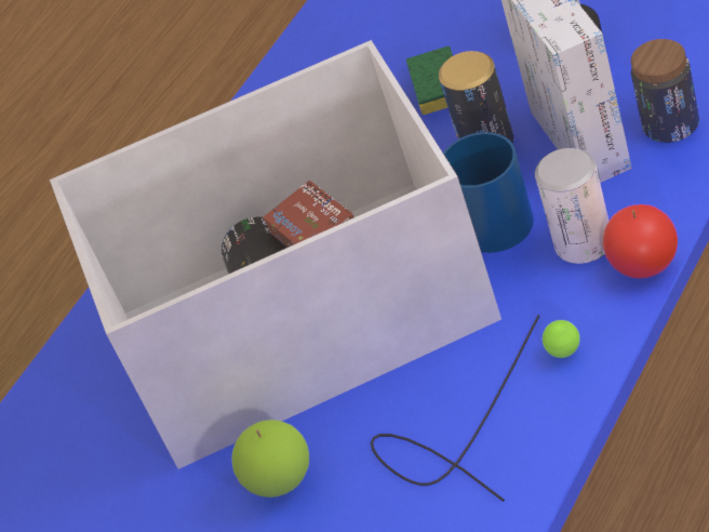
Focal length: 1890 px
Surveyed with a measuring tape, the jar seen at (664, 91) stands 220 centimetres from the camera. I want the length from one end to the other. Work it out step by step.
Depth = 220.0 cm, as given
Opposite edges: (654, 40), (674, 141)
Apparent size = √((674 - 654)² + (141 - 40)²) = 103 px
Physical size = depth × apparent size / focal length = 220.0 × 103 / 1890 = 12.0 cm
